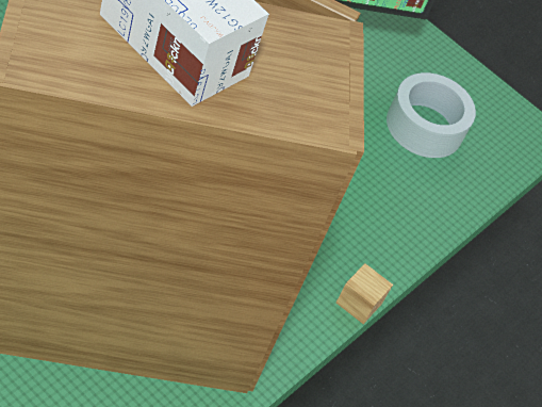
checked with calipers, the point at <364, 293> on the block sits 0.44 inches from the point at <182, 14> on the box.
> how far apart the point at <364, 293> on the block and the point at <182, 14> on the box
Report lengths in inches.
About 20.8 inches, going by the photo. Is 0.44 inches a typo?
